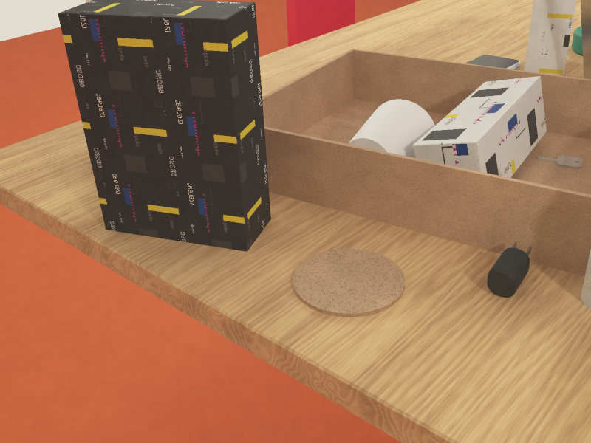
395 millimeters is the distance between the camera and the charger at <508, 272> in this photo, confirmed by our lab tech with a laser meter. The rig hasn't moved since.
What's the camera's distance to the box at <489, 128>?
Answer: 474 millimeters
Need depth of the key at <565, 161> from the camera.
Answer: 557 millimeters
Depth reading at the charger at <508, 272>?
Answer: 395 millimeters
